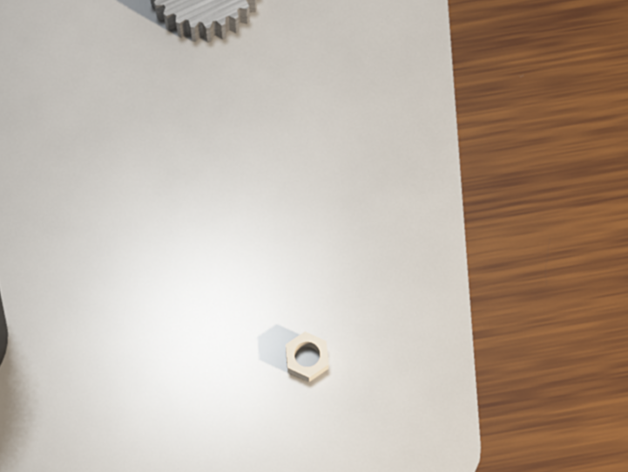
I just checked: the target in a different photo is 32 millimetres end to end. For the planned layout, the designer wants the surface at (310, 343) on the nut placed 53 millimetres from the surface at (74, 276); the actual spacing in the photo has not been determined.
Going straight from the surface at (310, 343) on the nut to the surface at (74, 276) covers 99 millimetres.
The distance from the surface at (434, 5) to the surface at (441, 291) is 124 millimetres.
